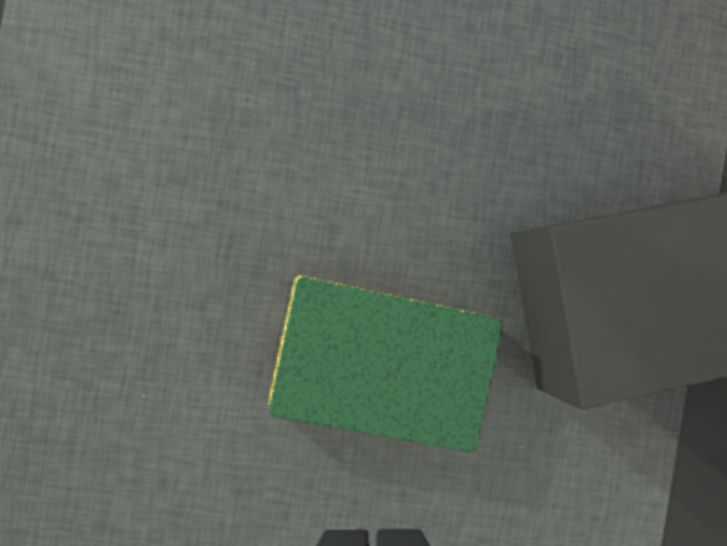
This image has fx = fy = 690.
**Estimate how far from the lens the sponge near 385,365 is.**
0.292 m

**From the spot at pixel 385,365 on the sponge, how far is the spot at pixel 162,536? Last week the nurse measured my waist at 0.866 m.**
0.126 m

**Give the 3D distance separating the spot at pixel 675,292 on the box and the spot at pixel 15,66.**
0.294 m

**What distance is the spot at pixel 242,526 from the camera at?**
0.31 m

